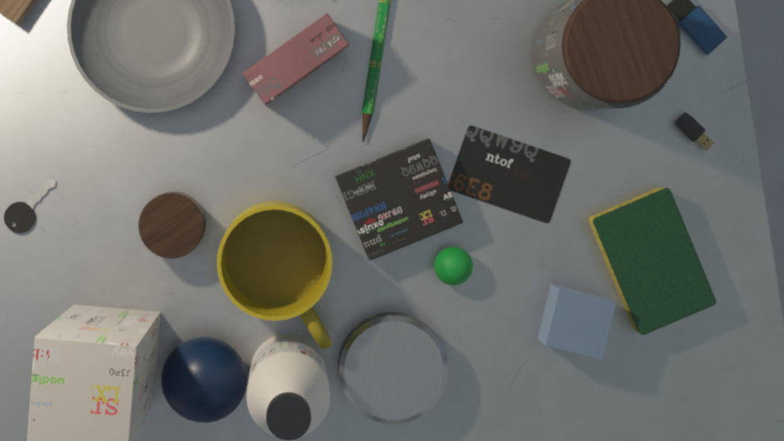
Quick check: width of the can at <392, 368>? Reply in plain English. I'd estimate 8.5 cm.
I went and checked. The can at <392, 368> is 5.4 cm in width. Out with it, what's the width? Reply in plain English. 5.4 cm, as you mentioned.
